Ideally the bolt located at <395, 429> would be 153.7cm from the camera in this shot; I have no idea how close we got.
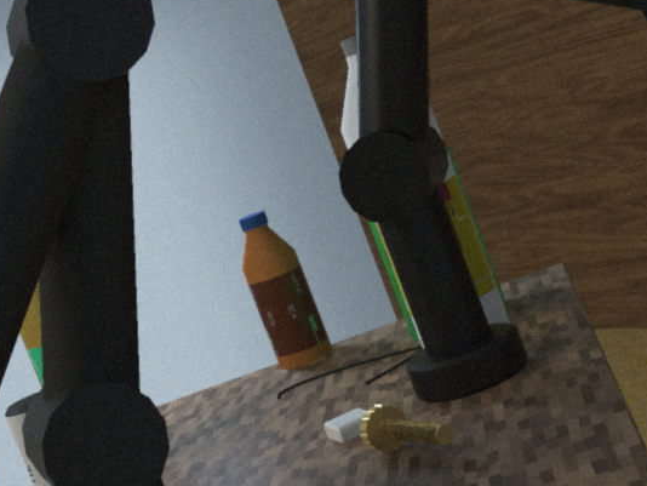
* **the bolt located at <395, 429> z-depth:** 128cm.
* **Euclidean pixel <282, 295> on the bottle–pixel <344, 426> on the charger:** 40.6cm.
